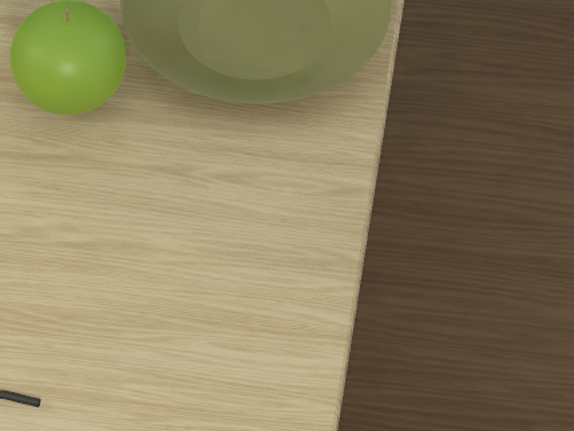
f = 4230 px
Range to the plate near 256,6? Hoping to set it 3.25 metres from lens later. 3.04 metres.
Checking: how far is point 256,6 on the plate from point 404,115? 0.8 metres.
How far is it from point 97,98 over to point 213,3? 0.15 metres.
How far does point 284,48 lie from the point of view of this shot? 3.01 metres.
